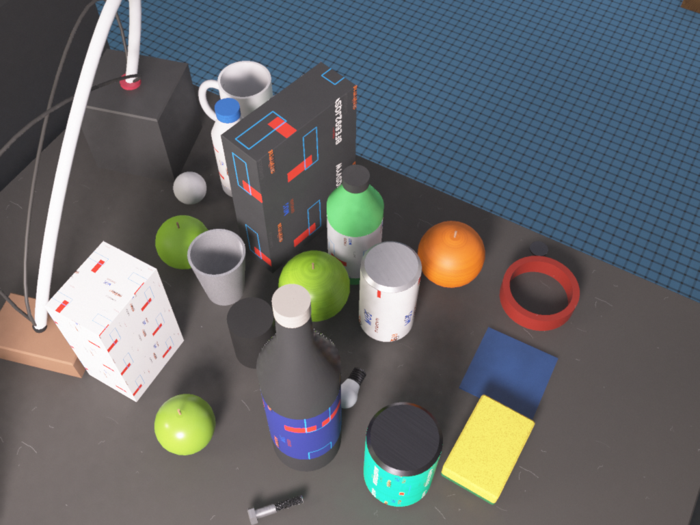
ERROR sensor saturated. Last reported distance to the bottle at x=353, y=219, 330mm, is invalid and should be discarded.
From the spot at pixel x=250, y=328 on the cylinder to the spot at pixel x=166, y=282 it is 177mm.
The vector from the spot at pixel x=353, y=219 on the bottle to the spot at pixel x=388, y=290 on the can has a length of 93mm.
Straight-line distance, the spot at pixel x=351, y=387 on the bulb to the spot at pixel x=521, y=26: 2024mm.
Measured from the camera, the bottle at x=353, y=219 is 845mm away.
